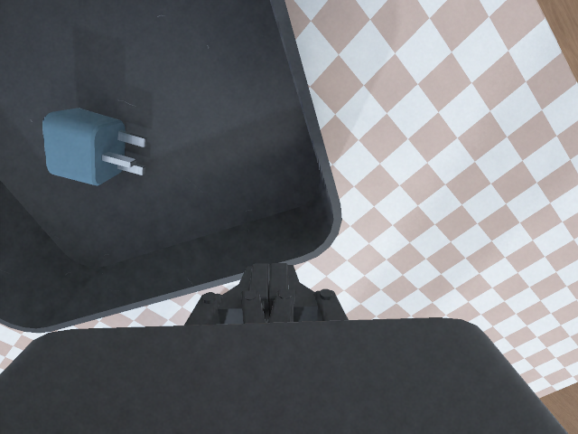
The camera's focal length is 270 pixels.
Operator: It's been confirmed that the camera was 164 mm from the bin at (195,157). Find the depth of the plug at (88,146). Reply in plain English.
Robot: The distance from the camera to the plug at (88,146) is 131 mm.
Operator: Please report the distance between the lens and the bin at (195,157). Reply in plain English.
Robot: The camera is separated from the bin at (195,157) by 164 mm.
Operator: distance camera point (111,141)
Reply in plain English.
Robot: Point (111,141) sits 145 mm from the camera.
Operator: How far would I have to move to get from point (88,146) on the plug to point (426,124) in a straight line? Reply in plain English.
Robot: Going straight from point (88,146) on the plug to point (426,124) covers 180 mm.
